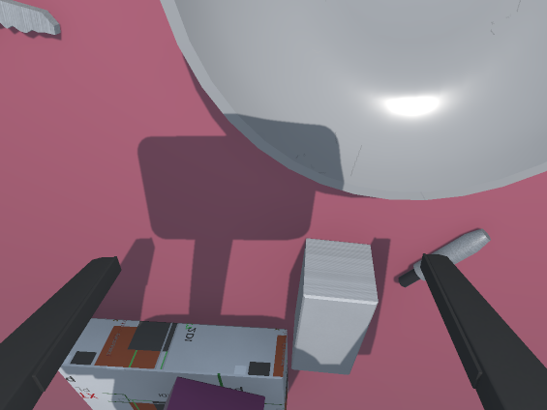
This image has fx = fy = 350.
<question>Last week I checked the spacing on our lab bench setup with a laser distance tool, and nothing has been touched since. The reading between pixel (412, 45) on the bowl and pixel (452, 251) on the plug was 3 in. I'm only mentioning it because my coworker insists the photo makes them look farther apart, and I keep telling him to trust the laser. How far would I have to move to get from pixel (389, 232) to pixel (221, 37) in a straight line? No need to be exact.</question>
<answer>4 in</answer>
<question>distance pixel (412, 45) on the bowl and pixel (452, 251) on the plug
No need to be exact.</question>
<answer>3 in</answer>
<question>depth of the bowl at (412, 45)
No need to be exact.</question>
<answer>3 in</answer>
